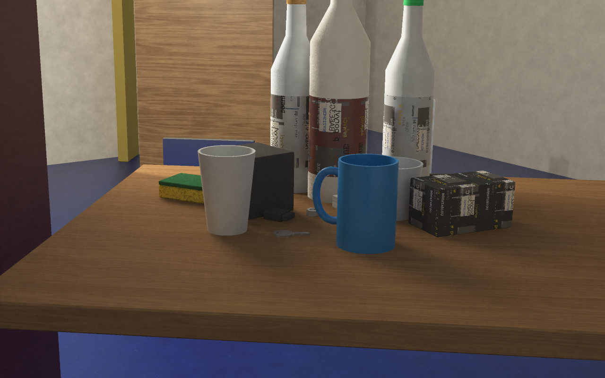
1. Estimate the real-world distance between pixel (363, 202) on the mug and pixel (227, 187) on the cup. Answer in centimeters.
17.6 centimeters
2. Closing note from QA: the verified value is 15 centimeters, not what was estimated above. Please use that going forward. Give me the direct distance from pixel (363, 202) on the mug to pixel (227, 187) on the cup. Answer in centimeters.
15 centimeters
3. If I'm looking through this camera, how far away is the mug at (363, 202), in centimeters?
82.6 centimeters
